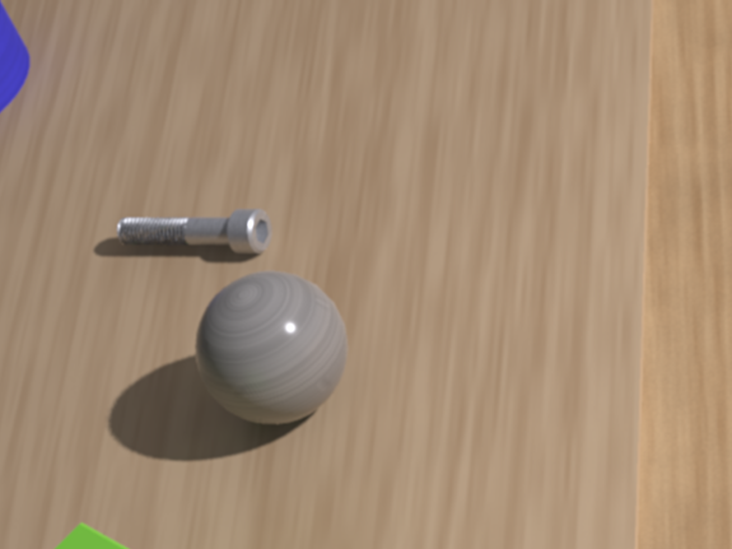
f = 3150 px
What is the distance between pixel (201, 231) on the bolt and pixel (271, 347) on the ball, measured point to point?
Roughly 0.092 m

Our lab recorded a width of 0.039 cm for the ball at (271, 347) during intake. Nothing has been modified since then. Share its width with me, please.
It looks closer to 0.039 m, so I'd double-check that 0.039 cm.

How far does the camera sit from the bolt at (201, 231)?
Roughly 0.886 m

